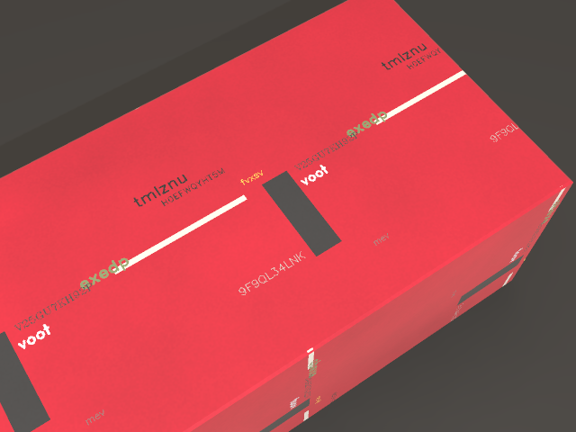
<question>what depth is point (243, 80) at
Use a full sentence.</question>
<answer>Point (243, 80) sits 22.8 centimeters from the camera.</answer>
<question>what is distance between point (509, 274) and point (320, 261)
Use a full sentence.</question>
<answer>Measured in 3D, the distance from point (509, 274) to point (320, 261) is 9 centimeters.</answer>
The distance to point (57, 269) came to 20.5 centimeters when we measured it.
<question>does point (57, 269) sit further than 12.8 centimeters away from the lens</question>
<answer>Yep.</answer>
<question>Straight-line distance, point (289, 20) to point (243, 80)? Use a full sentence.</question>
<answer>The segment joining point (289, 20) and point (243, 80) has a length of 11.4 centimeters.</answer>
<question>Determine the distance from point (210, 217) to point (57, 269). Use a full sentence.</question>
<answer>The vector from point (210, 217) to point (57, 269) has a length of 4.3 centimeters.</answer>
